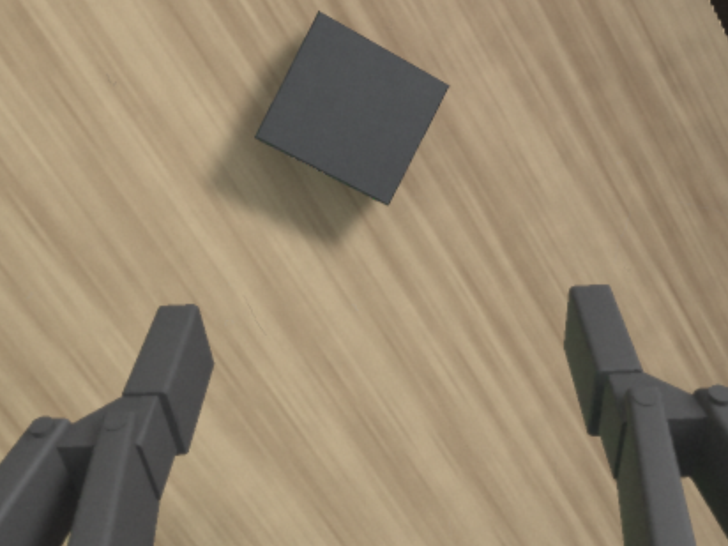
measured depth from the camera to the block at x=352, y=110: 285 millimeters.
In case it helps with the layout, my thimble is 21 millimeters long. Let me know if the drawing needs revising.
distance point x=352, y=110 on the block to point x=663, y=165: 162 millimeters.
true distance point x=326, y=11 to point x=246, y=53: 39 millimeters.
